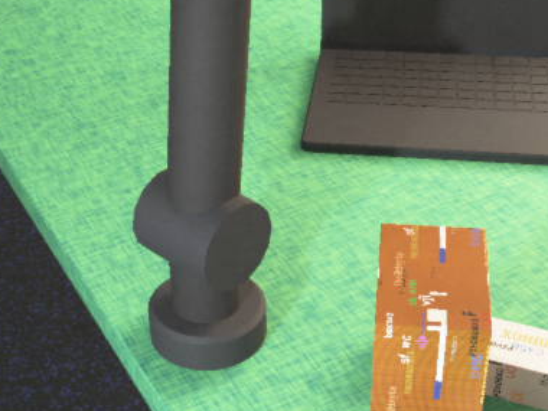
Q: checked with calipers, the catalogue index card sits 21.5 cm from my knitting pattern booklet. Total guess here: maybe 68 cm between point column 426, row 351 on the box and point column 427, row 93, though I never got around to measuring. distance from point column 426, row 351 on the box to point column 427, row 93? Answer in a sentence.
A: Measured in 3D, the distance from point column 426, row 351 on the box to point column 427, row 93 is 57.8 cm.
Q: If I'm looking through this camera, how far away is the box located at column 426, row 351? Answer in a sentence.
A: The camera is separated from the box located at column 426, row 351 by 67.1 cm.
